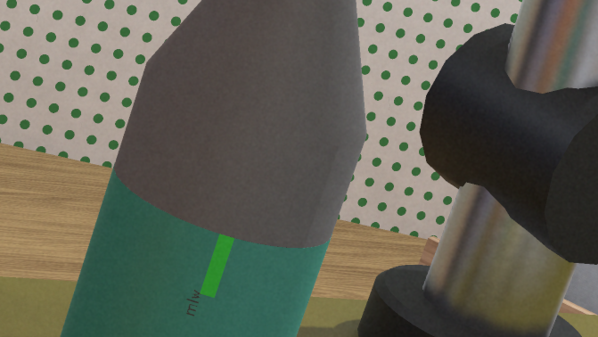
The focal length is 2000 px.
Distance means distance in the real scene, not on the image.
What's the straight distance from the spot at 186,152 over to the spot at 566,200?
36.4 cm
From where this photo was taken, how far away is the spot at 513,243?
98.3 cm
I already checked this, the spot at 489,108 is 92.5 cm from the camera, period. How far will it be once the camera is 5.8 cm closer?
86.7 cm
